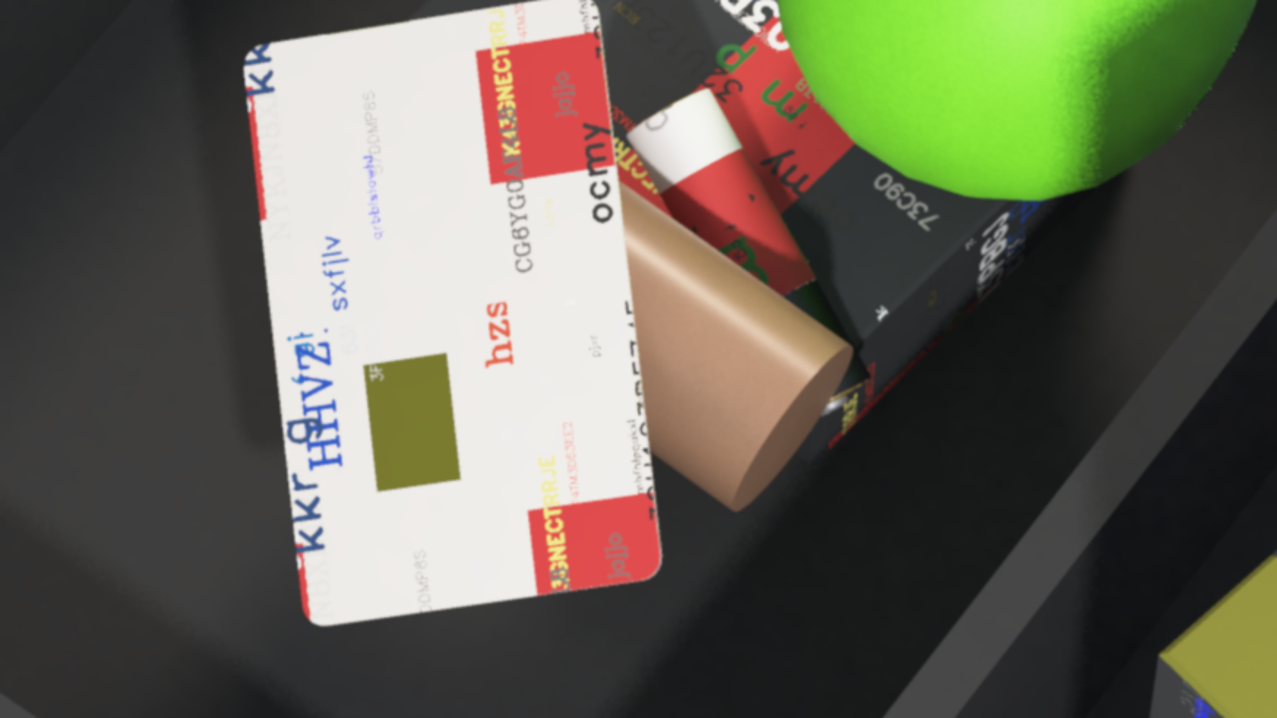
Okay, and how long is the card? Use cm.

9 cm

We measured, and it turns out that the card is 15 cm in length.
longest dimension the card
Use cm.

15 cm

